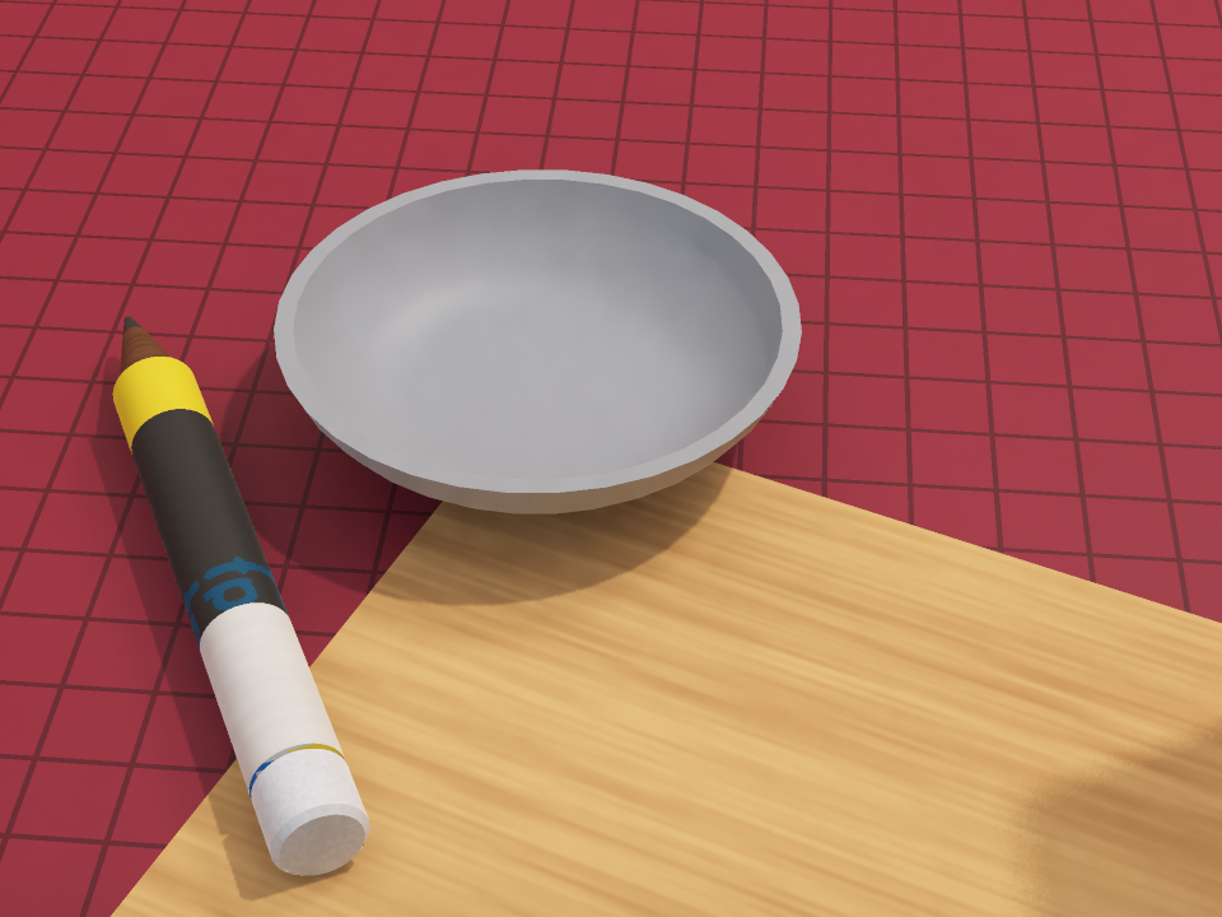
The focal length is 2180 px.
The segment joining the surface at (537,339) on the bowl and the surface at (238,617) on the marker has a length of 8.5cm.
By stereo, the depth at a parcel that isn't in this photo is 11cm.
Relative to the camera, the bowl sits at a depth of 36.4cm.
